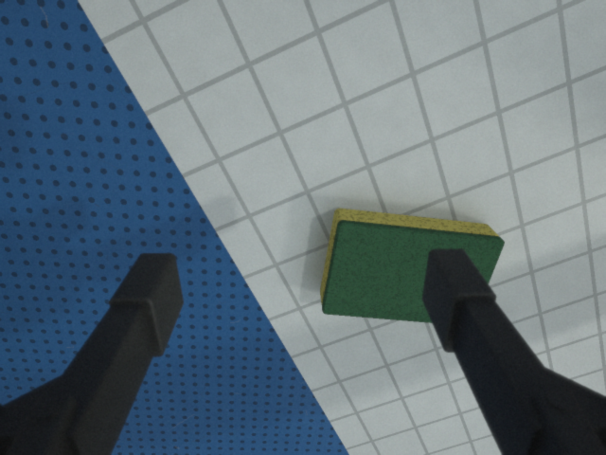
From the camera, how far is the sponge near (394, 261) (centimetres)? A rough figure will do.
It's 25 centimetres away.
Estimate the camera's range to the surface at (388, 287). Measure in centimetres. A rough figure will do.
Around 26 centimetres.
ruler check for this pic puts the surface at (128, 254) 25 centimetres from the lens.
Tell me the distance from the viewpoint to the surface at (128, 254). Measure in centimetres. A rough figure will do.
Based on your figure, 25 centimetres.
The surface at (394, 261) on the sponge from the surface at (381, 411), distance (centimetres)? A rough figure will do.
I get 15 centimetres.
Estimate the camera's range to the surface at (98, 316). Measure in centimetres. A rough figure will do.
27 centimetres from the camera.
